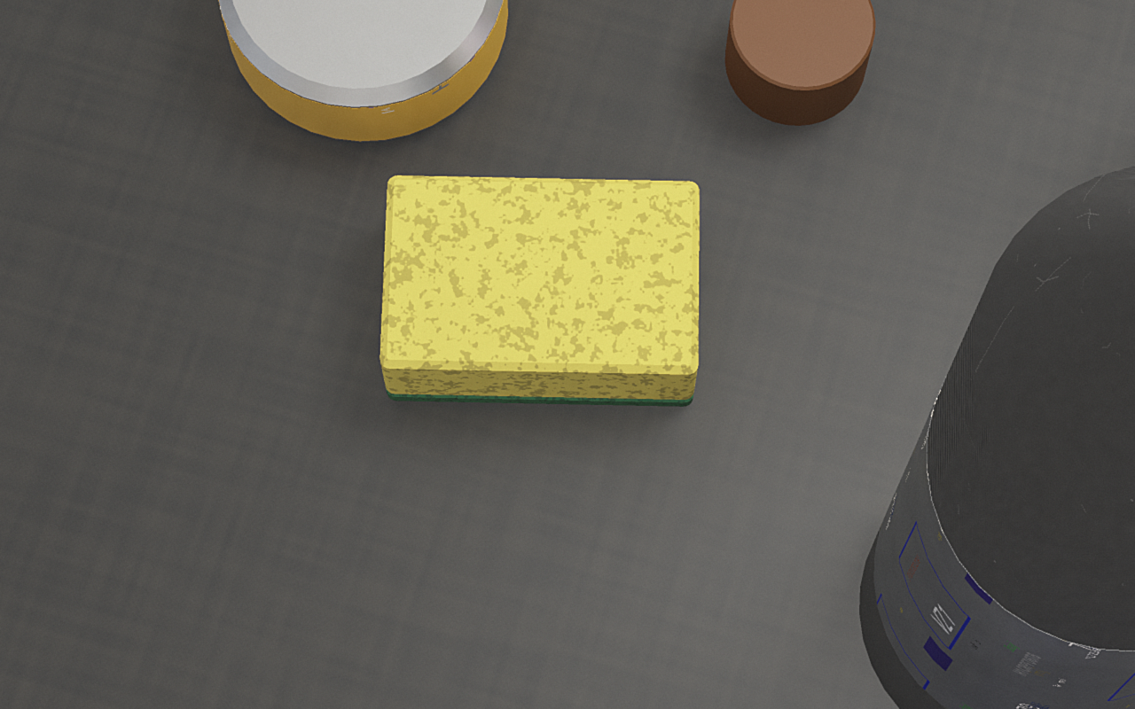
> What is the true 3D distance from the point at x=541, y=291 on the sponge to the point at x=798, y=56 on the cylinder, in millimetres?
A straight line from the point at x=541, y=291 on the sponge to the point at x=798, y=56 on the cylinder would be 106 millimetres long.
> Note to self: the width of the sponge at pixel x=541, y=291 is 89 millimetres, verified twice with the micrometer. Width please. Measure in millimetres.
The physical width of the sponge at pixel x=541, y=291 comes out to 89 millimetres.
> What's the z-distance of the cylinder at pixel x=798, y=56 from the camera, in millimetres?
The camera is separated from the cylinder at pixel x=798, y=56 by 820 millimetres.
